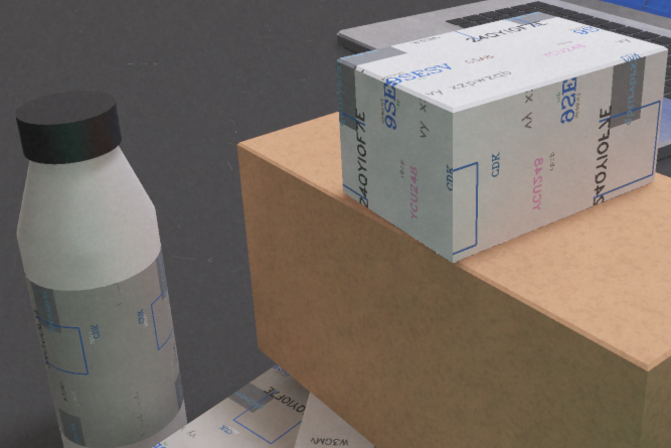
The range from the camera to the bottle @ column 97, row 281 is 281 mm.
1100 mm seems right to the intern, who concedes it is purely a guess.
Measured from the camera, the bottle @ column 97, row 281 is 281 mm away.
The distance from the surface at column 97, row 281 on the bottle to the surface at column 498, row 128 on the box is 143 mm.
